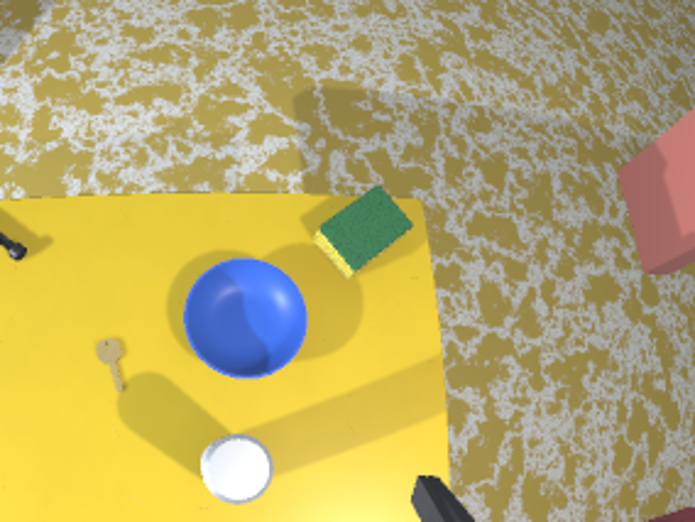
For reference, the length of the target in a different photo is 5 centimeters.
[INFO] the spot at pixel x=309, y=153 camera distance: 159 centimeters
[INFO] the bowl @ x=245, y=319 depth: 53 centimeters
